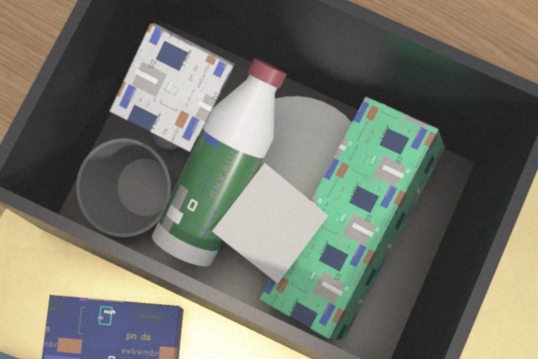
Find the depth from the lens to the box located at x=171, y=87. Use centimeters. 71.6 centimetres
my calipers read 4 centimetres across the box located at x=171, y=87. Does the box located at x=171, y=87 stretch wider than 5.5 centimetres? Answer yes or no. no
